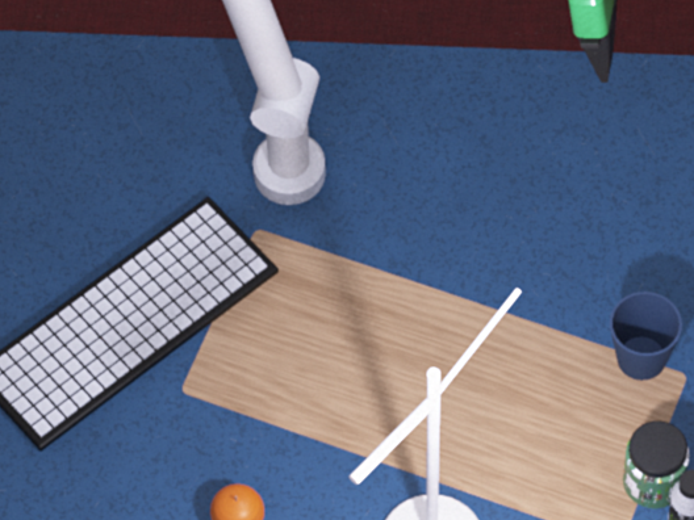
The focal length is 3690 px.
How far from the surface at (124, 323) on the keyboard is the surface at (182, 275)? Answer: Around 0.3 ft.
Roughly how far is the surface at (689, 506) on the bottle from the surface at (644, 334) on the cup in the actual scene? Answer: Around 0.9 ft.
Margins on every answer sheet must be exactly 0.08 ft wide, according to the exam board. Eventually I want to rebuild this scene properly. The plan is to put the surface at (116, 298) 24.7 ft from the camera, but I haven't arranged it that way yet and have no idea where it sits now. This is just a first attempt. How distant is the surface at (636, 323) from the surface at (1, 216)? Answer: Around 2.5 ft.
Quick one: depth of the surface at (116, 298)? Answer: Around 14.2 ft.
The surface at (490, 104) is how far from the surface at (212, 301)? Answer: Around 1.4 ft.
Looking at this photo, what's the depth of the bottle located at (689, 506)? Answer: Around 13.5 ft.
